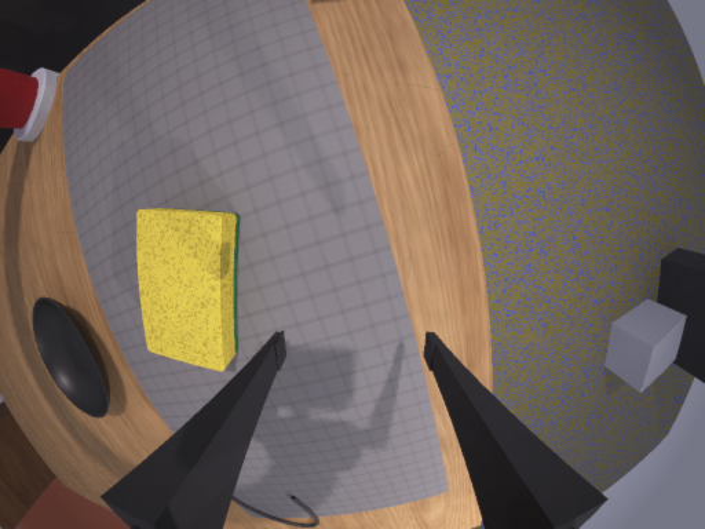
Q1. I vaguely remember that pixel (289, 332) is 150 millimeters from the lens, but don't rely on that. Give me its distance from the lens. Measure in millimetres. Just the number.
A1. 188

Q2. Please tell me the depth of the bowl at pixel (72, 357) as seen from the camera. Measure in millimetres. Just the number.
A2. 194

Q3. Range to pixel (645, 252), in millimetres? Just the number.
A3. 1060

